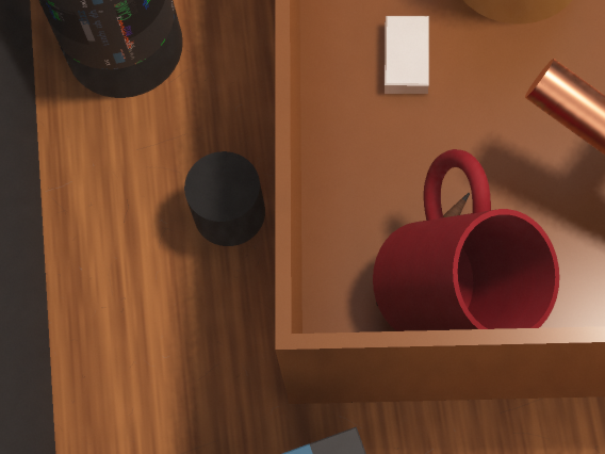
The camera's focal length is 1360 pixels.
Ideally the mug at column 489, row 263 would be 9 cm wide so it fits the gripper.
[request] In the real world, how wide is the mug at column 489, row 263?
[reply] 9.6 cm.
